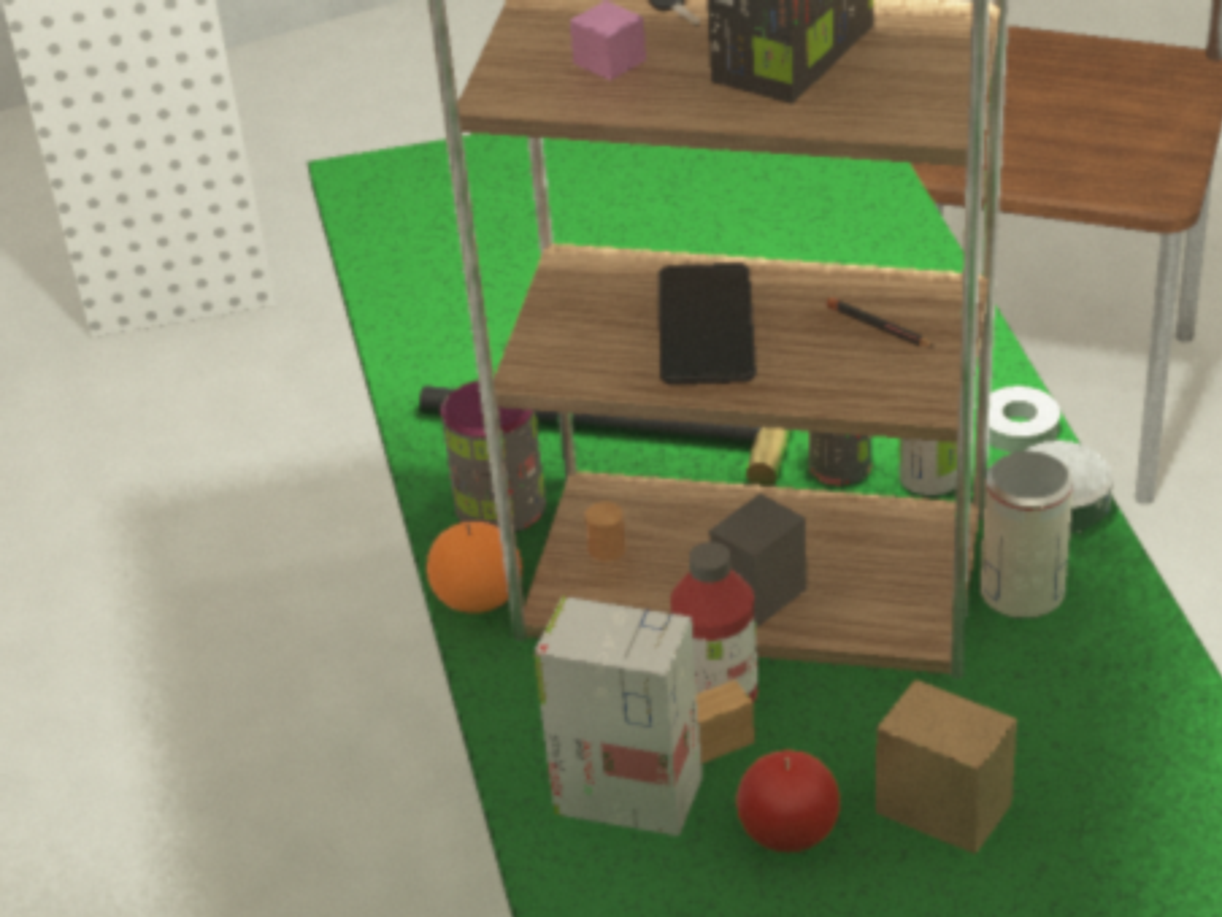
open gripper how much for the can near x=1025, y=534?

0.06 meters

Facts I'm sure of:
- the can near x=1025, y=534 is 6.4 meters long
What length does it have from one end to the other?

It looks closer to 0.13 meters, so I'd double-check that 6.4 meters.

